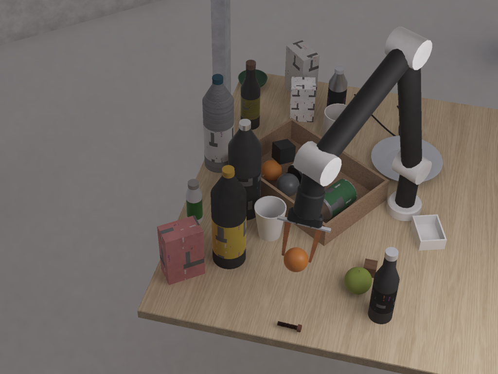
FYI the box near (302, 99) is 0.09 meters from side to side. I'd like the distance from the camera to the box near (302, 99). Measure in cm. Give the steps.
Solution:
Real span ~ 9.0 cm (from the question)
Endpoints: (290, 98), (315, 100)
Span in pixels = sqrt((315 - 290)**2 + (100 - 98)**2) = 25 px
Focal length ~ 830 px
Depth = focal length * real span / span in pixels = 830 * 9.0 / 25 = 298.8 cm
